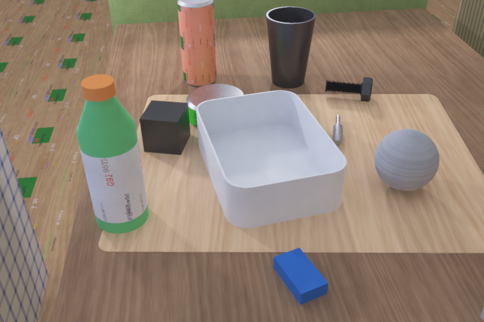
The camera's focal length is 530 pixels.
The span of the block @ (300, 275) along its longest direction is 5.3 cm.
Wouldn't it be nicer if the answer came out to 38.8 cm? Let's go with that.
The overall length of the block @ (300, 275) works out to 5.3 cm.
